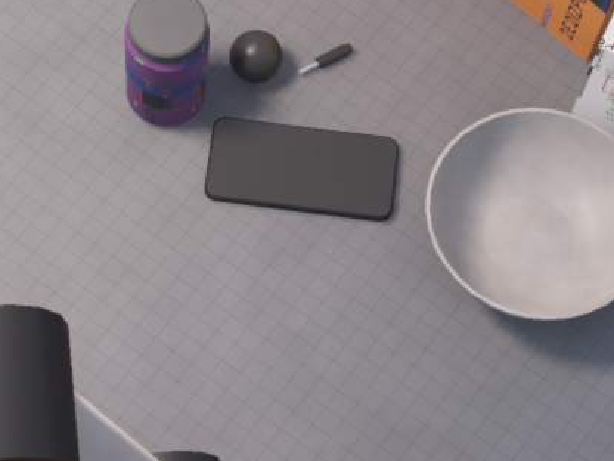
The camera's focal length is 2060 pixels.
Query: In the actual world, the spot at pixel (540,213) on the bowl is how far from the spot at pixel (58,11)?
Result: around 420mm
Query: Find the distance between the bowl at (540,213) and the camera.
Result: around 1620mm
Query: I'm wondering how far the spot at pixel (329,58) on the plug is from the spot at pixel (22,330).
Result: around 668mm
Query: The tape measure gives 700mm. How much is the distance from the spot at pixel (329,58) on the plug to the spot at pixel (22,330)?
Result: 700mm
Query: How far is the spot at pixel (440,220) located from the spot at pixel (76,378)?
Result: around 317mm
